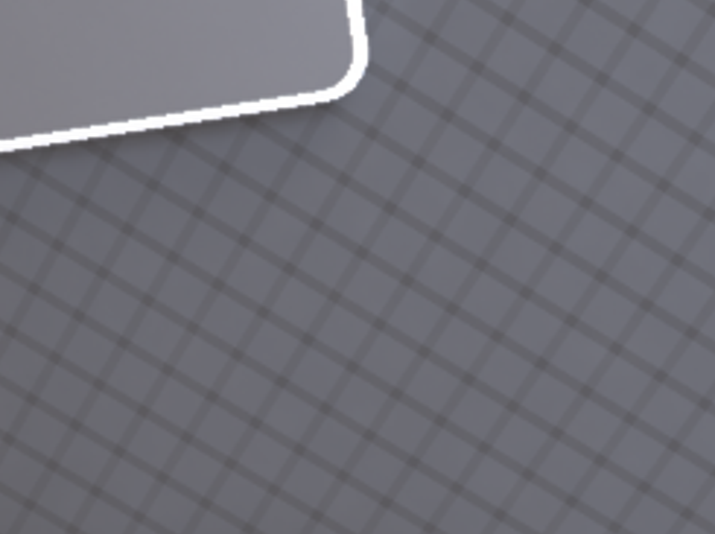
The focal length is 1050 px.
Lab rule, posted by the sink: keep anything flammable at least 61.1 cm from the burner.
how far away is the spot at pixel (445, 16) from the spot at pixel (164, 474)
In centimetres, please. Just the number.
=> 11.9
